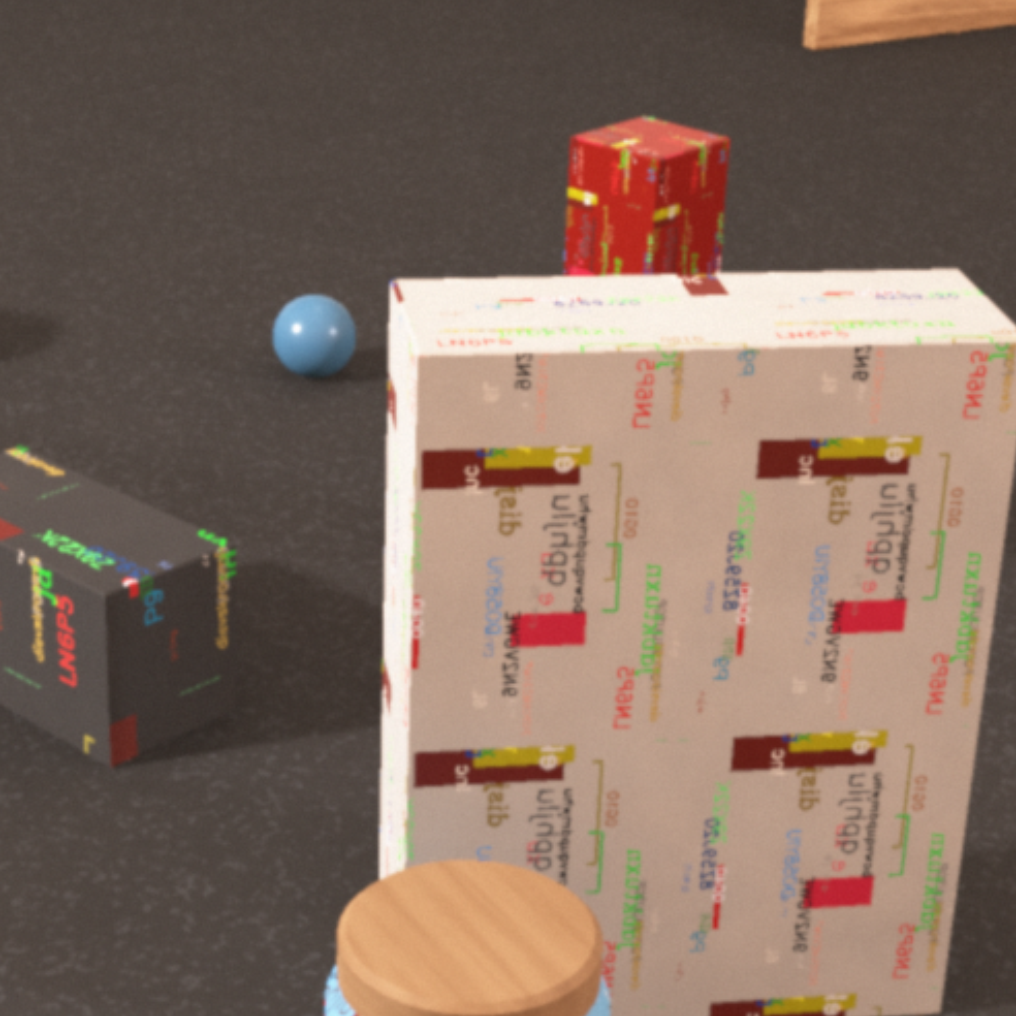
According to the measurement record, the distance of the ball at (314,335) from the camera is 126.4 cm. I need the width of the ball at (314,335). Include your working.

Depth ≈ 126.4 cm (your figure)
Edge pixels: (273, 336), (354, 336)
Apparent size = 354 - 273 = 81 px
Focal length ≈ 2400 px
True size = depth × apparent size / focal length = 126.4 × 81 / 2400 = 4.3 cm
